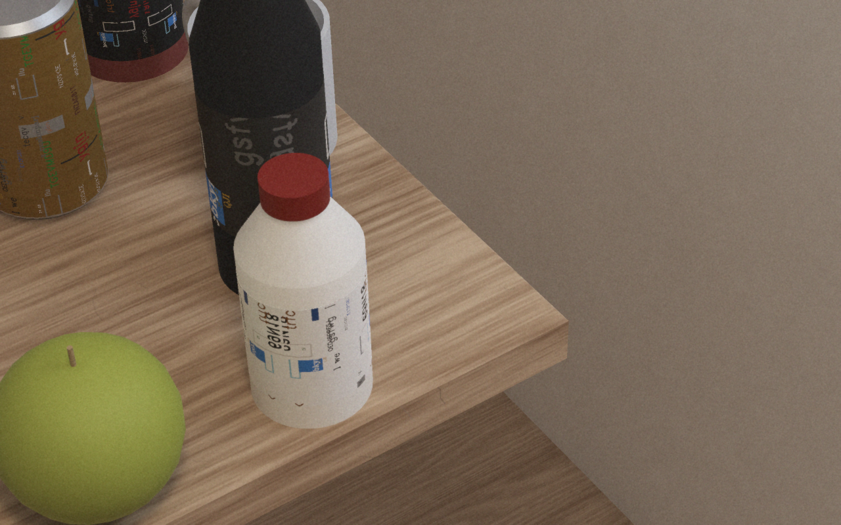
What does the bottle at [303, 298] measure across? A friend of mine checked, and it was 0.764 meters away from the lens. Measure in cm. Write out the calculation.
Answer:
Depth ≈ 76.4 cm, as given
Edge pixels: (239, 297), (367, 283)
Apparent size = √((367 − 239)² + (297 − 283)²) = 129 px
Focal length ≈ 1750 px
Actual size = depth × apparent size / focal length = 76.4 × 129 / 1750 = 5.6 cm
